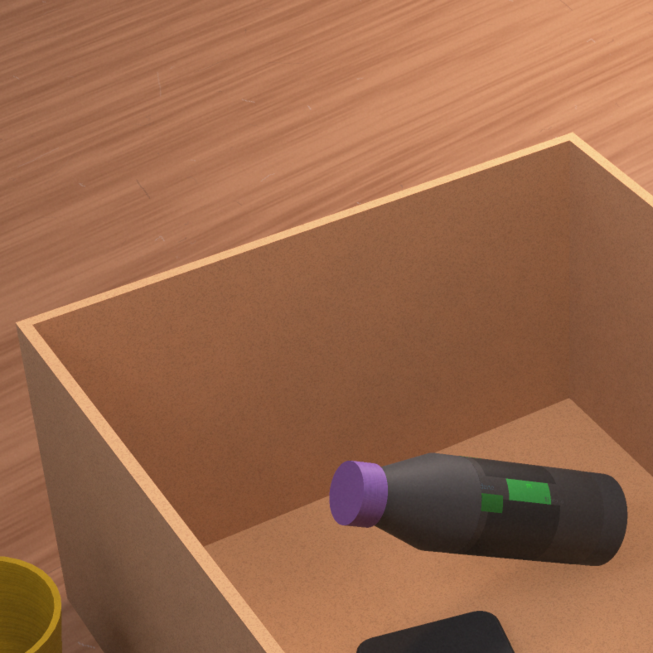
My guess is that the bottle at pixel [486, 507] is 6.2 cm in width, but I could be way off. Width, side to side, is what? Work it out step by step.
Depth ≈ 103.0 cm
Edge pixels: (473, 554), (483, 459)
Size in the image = √((483 - 473)² + (554 - 459)²) = 96 px
Focal length ≈ 2170 px
Real size = depth × size in the image / focal length = 103.0 × 96 / 2170 = 4.6 cm
